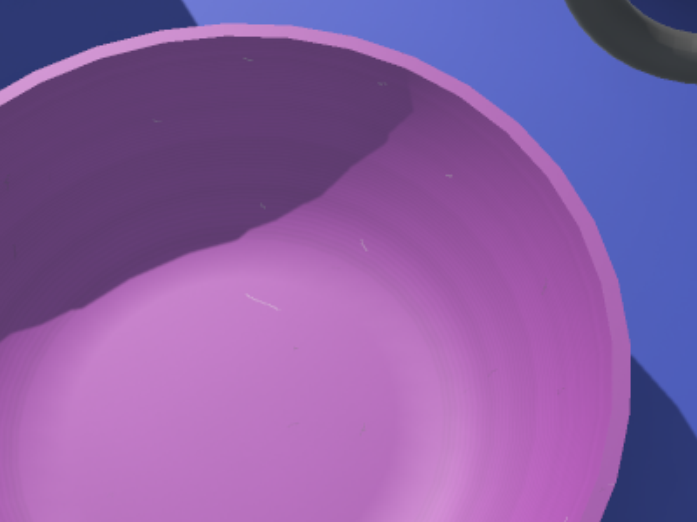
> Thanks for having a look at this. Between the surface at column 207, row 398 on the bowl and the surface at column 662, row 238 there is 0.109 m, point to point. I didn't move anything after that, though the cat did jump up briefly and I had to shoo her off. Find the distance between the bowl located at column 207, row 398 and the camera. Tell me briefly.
Depth: 0.355 m.
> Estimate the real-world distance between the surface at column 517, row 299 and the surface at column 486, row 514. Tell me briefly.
0.047 m
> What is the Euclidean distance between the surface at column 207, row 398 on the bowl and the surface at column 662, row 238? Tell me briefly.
I get 0.109 m.
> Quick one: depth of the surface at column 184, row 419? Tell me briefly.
The depth is 0.353 m.
